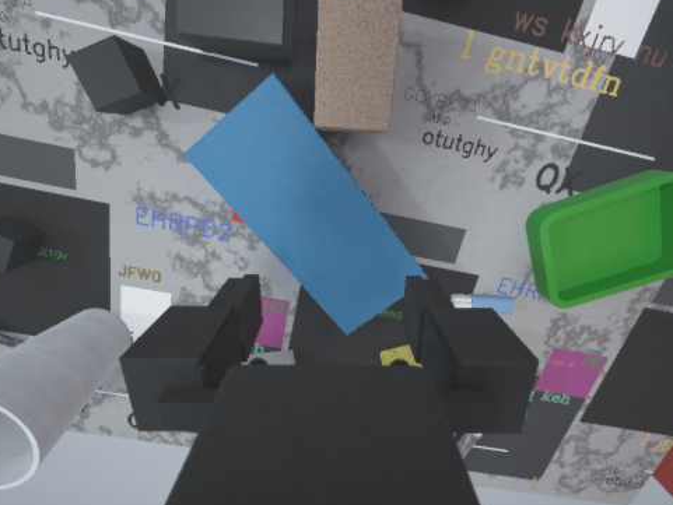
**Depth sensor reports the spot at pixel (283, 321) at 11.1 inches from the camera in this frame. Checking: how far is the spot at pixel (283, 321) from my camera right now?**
11.1 inches

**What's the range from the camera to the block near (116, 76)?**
7.4 inches

